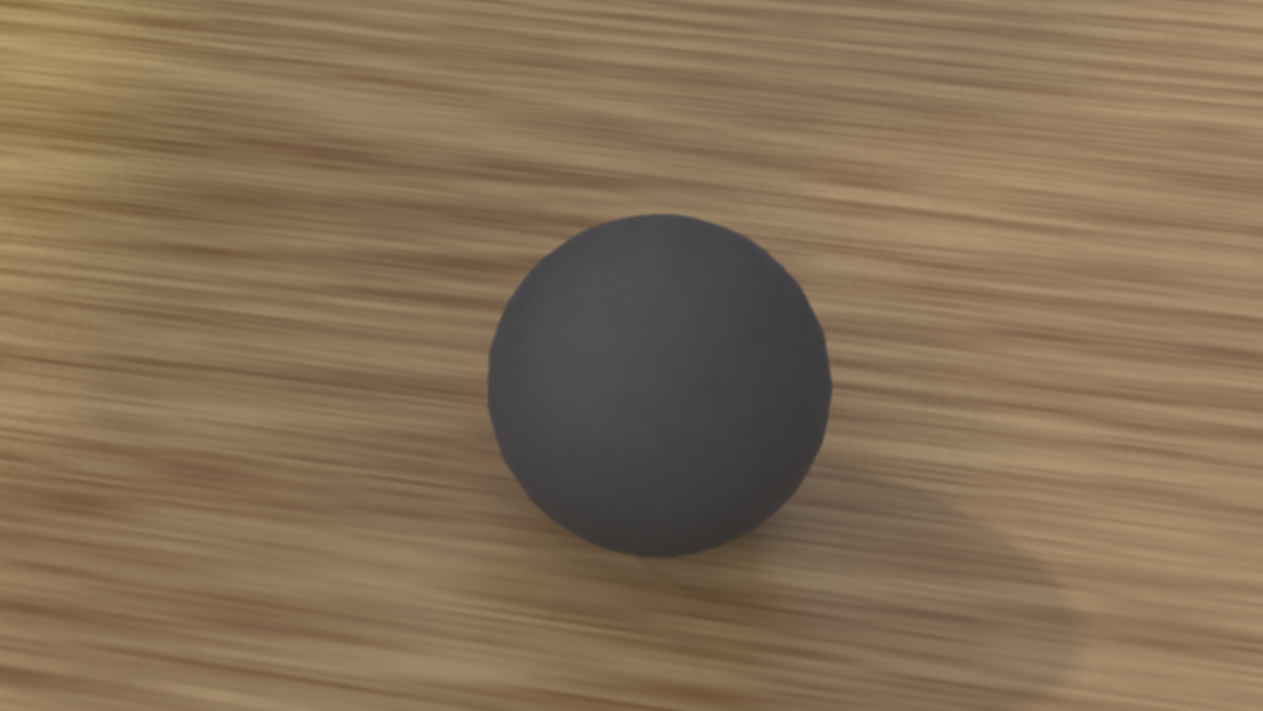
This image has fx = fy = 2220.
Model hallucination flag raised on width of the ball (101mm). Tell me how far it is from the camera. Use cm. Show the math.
Actual span ≈ 5.5 cm
Edges: (488, 385), (831, 385)
Span in the image = 831 - 488 = 343 px
Depth = focal length * actual span / span in the image = 2220 * 5.5 / 343 = 35.6 cm
